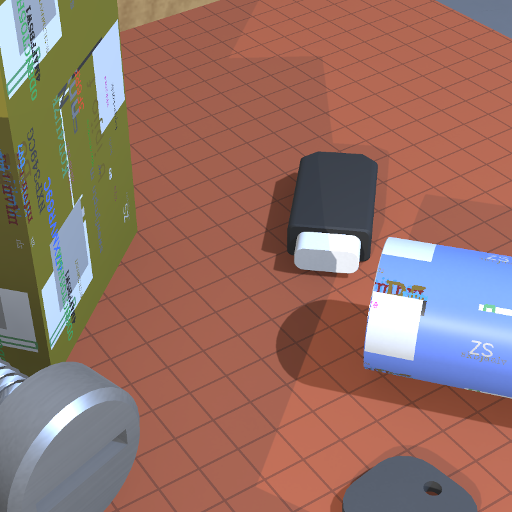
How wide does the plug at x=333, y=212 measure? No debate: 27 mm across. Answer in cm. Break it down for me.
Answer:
Physical span ≈ 2.7 cm (as stated)
There's nothing to calculate: the width is 2.7 cm.
